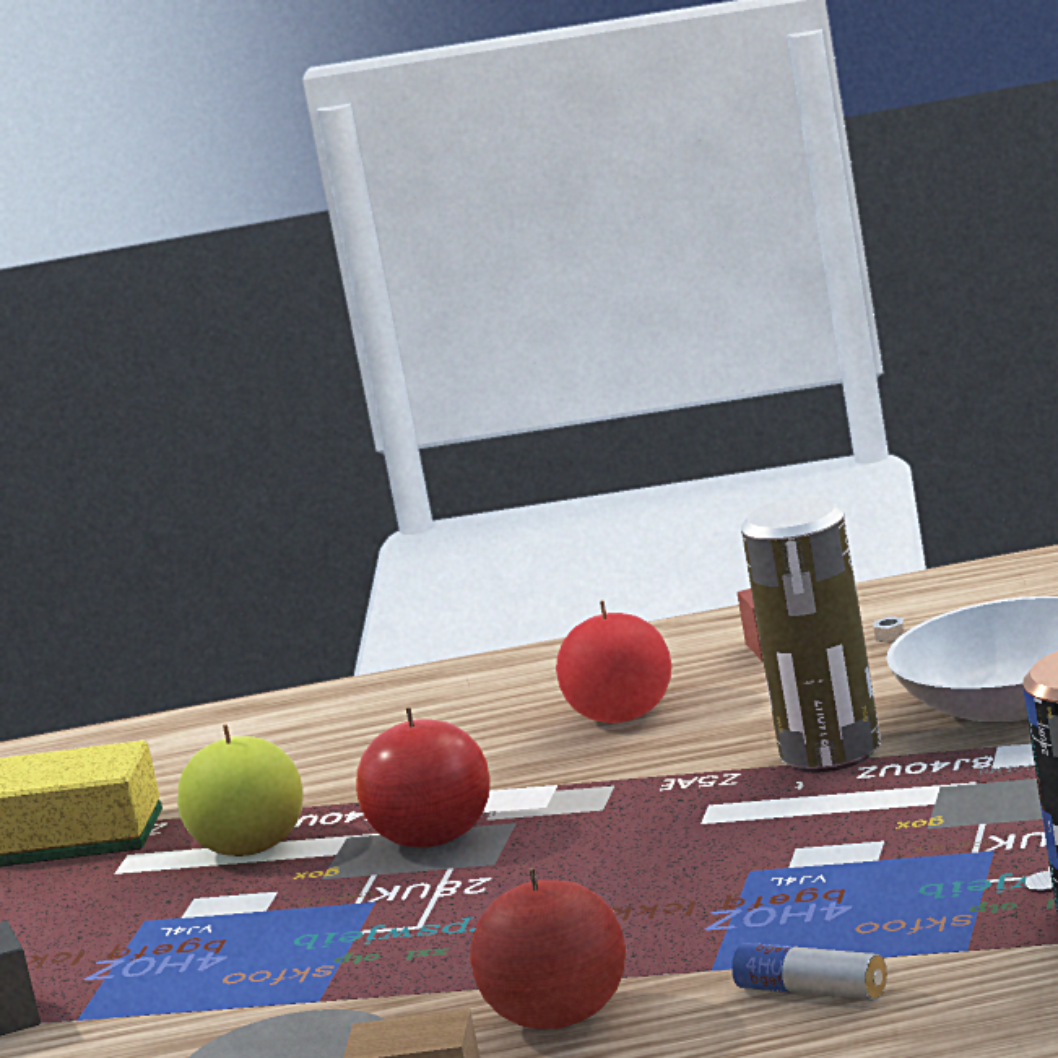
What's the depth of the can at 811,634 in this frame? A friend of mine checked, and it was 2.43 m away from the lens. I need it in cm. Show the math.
Depth = 243.0 cm (your figure)
So the depth is 243.0 cm.
